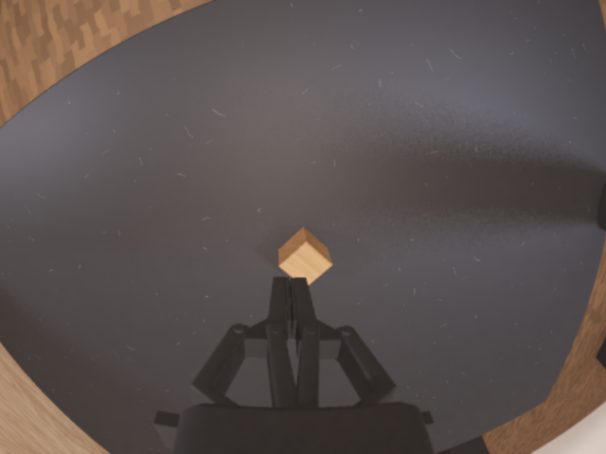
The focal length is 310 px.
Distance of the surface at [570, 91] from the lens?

227 millimeters

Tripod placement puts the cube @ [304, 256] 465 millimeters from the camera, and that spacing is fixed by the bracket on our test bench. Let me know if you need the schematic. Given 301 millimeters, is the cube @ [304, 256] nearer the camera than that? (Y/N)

N

